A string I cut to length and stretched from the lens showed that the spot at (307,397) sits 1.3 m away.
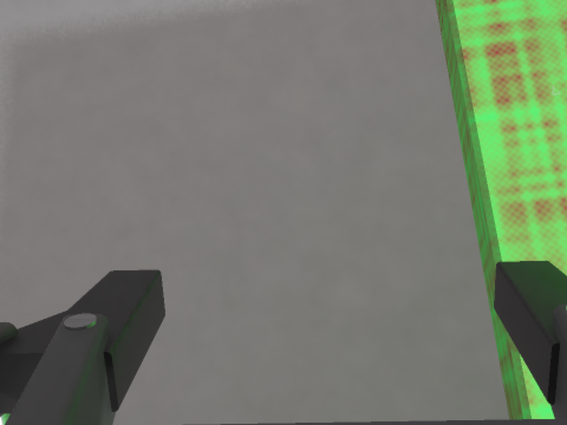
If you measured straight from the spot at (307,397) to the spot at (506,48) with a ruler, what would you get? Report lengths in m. It comes to 1.107 m.
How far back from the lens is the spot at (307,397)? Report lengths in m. Using the given value, 1.3 m.
